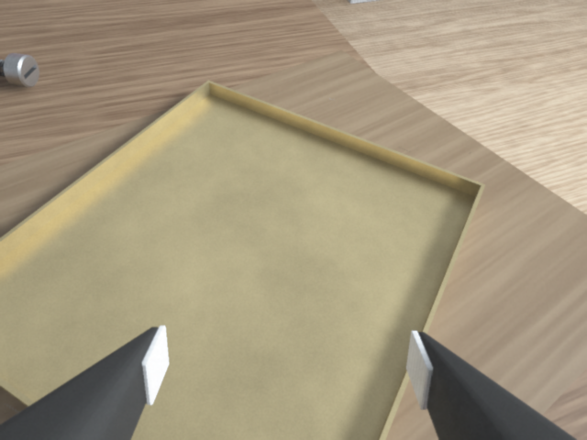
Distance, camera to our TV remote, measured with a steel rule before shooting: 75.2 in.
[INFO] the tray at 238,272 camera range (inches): 9
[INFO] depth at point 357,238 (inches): 9.7
